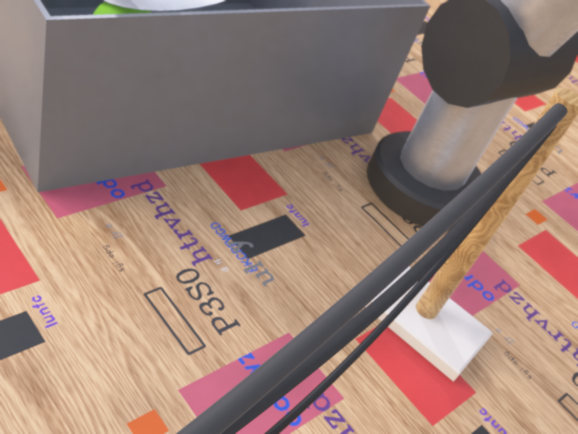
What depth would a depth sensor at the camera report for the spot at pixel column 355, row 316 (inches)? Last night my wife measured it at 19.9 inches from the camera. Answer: 19.9 inches
